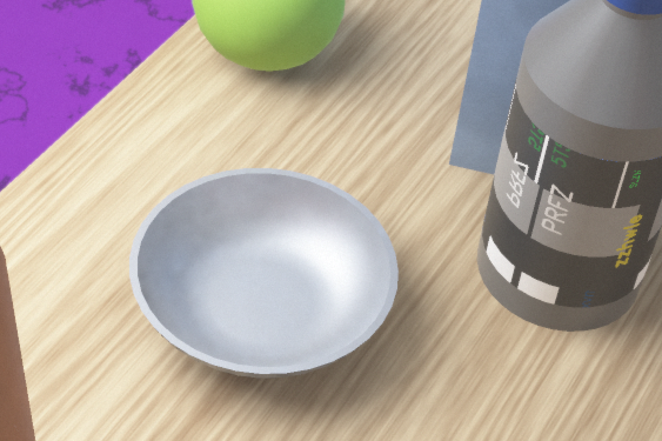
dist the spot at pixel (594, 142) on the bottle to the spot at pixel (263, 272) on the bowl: 0.15 m
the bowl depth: 0.63 m
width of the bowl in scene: 0.1 m
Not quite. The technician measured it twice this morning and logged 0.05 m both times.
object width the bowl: 0.05 m
